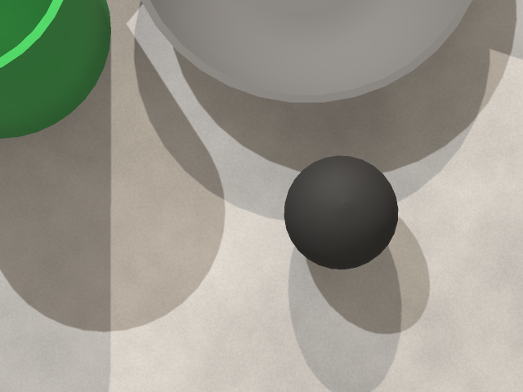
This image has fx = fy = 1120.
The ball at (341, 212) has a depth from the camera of 15.7 inches.
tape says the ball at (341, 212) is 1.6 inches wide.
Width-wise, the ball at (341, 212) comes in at 1.6 inches.
